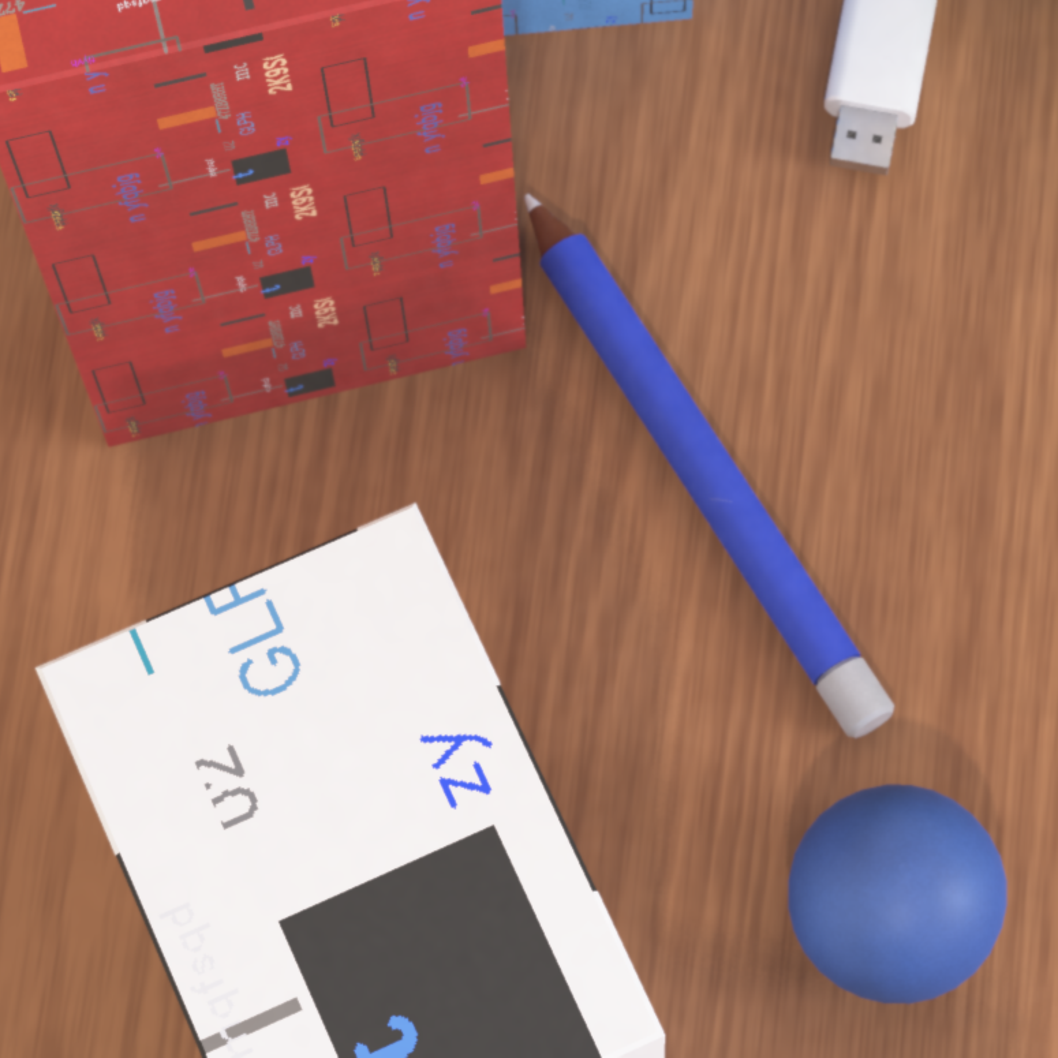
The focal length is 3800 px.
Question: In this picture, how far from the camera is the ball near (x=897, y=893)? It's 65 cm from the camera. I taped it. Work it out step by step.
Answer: Distance from the camera: about 65.0 cm (given)
Answer: 65.0 cm
